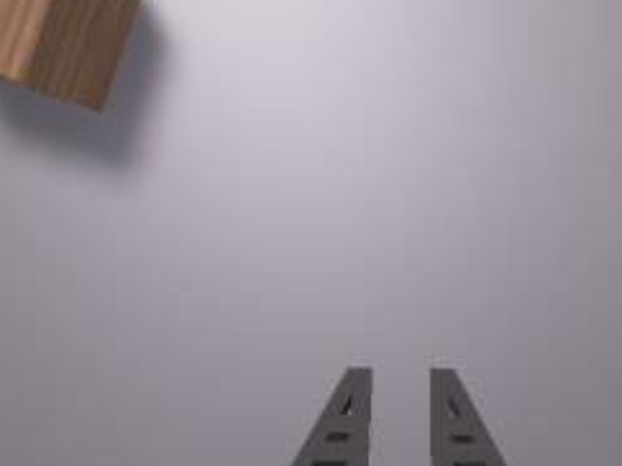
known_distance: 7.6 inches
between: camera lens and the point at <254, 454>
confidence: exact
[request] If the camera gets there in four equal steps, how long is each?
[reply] That comes to 1.9 inches.
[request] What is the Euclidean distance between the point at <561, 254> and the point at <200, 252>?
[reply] Straight line: 4.2 inches.
